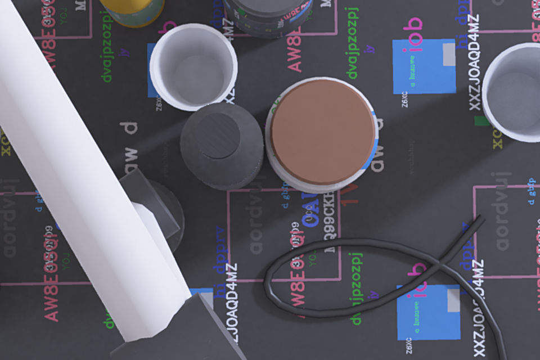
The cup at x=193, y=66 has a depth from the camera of 1.307 metres.
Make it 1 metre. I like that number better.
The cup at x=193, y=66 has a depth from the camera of 1.307 metres.
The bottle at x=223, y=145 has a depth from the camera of 1.078 metres.
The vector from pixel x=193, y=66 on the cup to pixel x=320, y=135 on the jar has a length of 0.163 metres.
